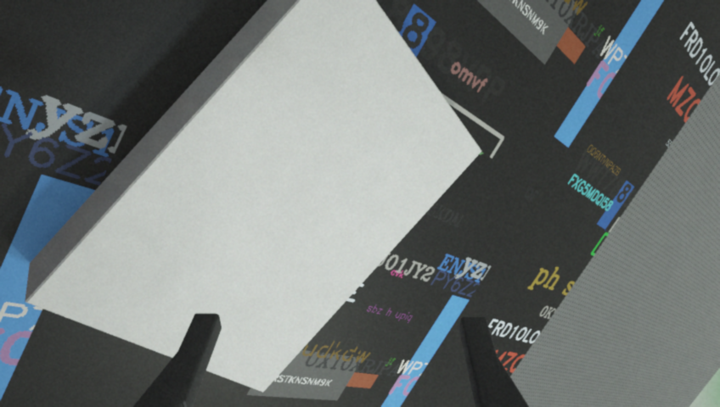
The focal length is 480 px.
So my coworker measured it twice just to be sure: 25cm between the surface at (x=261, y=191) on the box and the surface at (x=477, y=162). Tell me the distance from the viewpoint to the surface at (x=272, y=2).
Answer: about 31.8cm
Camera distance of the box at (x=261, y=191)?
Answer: about 33.7cm
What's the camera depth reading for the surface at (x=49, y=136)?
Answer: about 30.2cm
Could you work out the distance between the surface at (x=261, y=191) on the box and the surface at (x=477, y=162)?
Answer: 25cm
